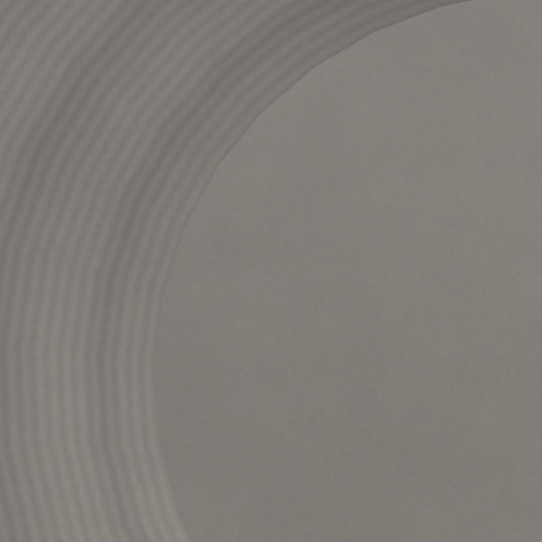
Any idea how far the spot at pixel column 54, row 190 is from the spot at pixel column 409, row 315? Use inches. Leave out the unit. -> 2.2
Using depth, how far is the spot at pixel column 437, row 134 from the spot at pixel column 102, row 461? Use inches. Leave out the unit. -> 3
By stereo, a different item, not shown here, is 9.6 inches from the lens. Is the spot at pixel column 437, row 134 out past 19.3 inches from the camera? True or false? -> False
